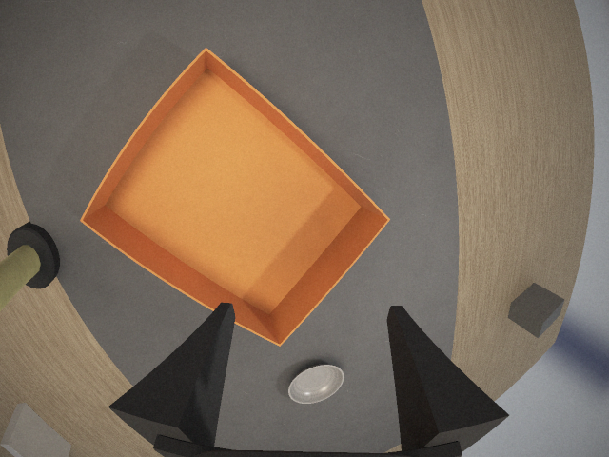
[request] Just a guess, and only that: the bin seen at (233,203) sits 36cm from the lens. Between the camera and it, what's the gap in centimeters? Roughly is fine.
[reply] Its depth is about 34cm.
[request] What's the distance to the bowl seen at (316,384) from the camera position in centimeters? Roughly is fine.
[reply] Approximately 48cm.
